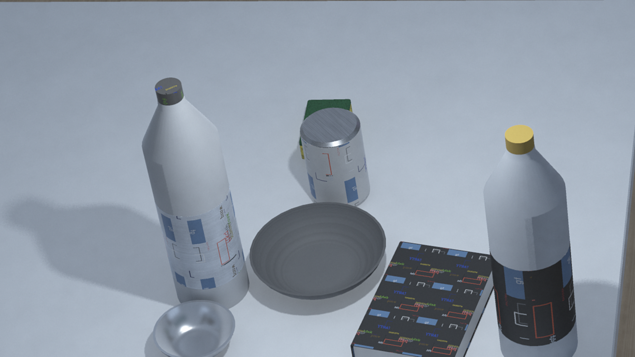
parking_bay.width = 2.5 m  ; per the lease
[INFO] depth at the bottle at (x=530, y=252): 2.4 m
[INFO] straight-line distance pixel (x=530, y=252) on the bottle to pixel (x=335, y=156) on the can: 0.38 m
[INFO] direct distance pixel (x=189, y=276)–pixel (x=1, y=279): 0.27 m
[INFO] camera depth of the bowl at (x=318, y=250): 2.71 m
